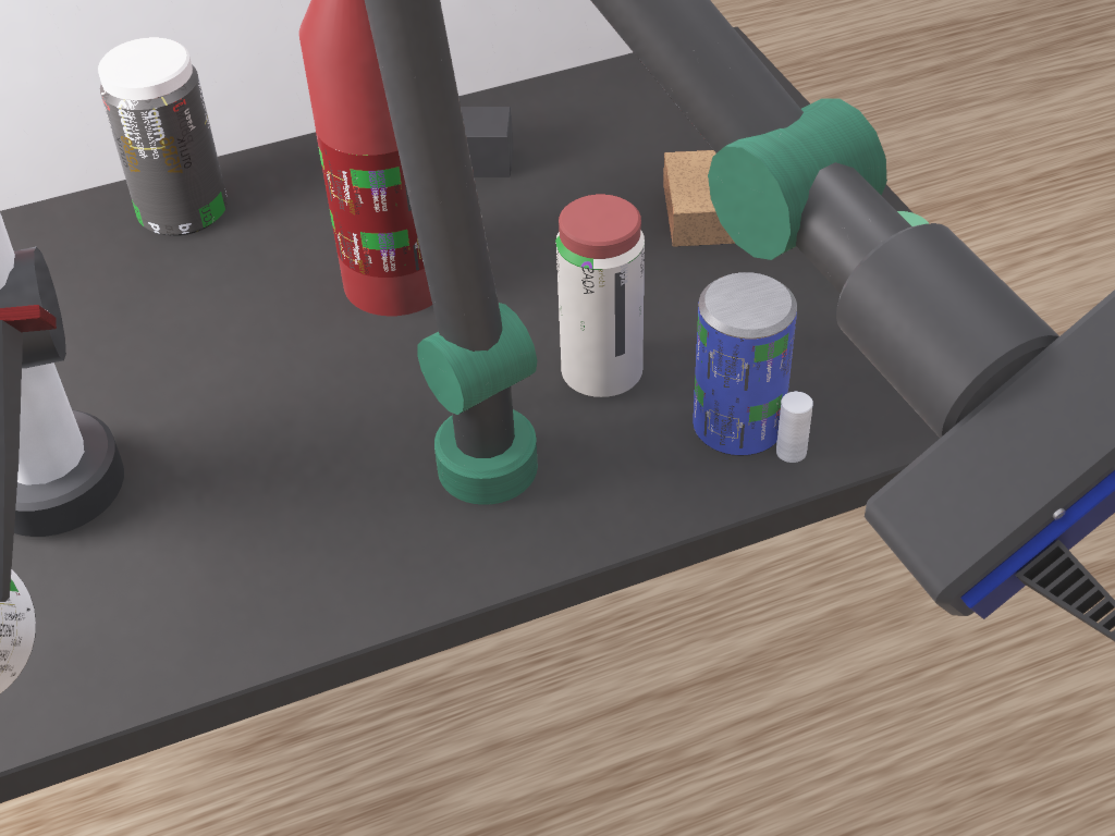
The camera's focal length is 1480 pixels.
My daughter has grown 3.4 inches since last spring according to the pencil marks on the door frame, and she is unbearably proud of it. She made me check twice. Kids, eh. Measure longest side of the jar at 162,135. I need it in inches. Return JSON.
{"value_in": 6.4}
